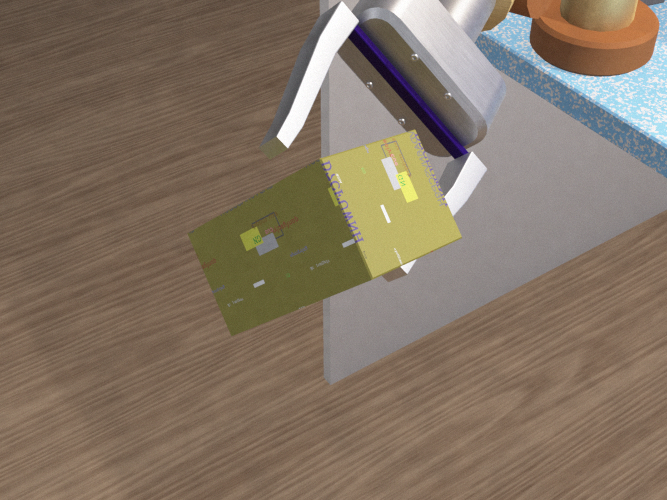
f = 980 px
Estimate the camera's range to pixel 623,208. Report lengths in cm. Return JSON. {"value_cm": 187}
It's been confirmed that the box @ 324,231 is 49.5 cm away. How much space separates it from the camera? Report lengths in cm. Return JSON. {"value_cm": 49.5}
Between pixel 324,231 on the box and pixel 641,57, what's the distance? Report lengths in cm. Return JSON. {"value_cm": 52.3}
